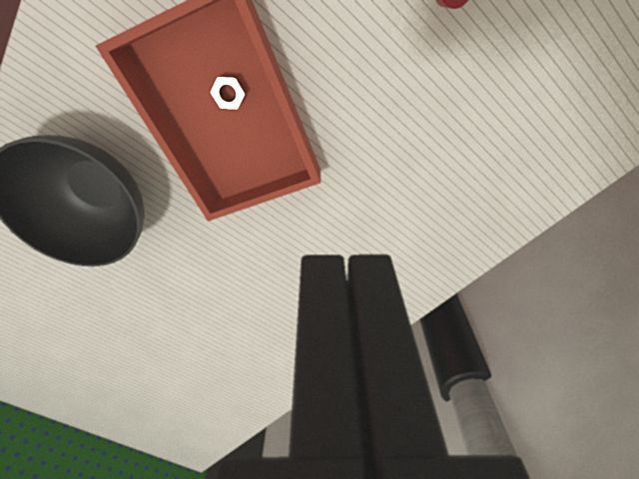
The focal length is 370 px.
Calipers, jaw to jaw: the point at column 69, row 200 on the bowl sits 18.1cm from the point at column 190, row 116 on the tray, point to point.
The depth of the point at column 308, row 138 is 37.7cm.
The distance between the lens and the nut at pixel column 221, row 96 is 34.5cm.
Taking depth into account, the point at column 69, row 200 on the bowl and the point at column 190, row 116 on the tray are 18.1cm apart.
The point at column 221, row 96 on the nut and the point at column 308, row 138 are 9.2cm apart.
